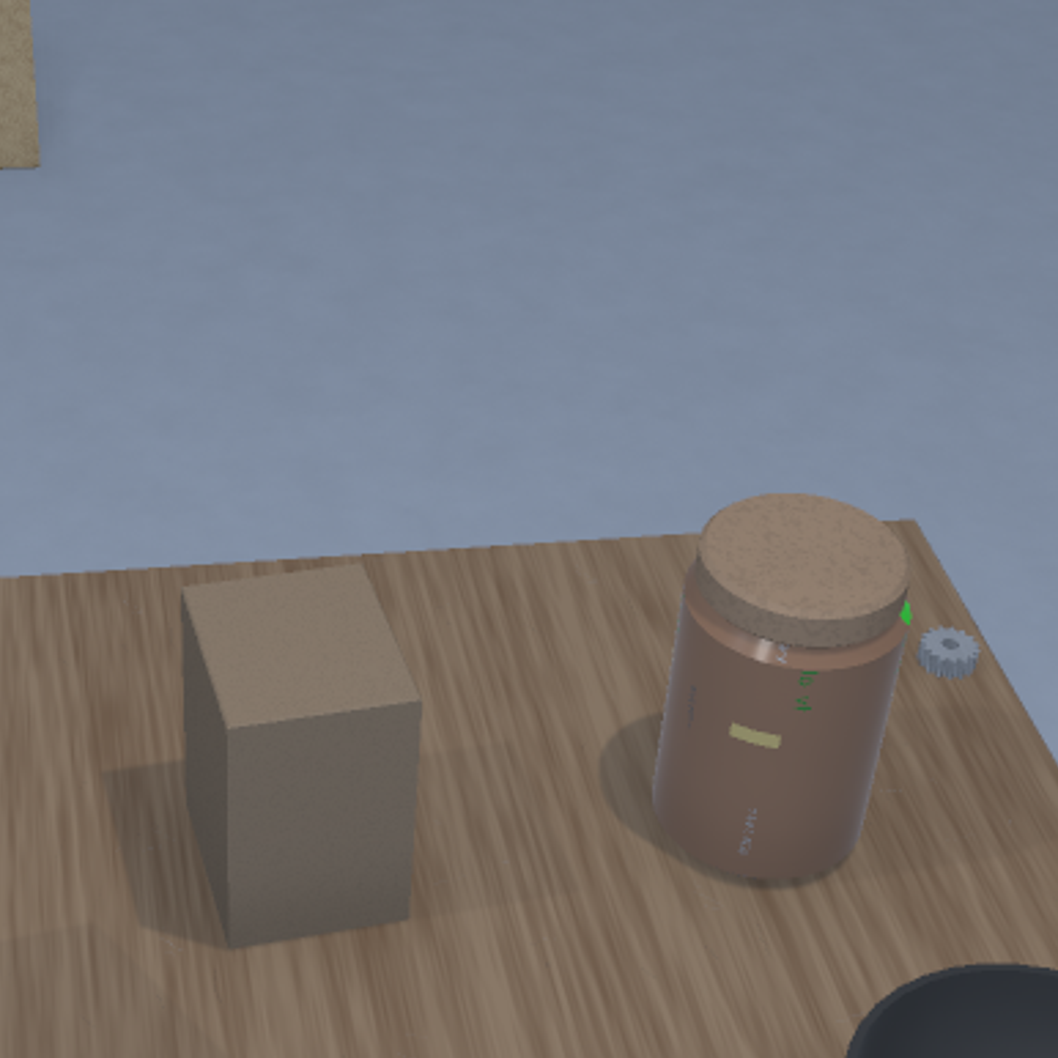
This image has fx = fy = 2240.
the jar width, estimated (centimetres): 7
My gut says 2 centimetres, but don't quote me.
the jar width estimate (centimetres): 7
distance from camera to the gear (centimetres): 86
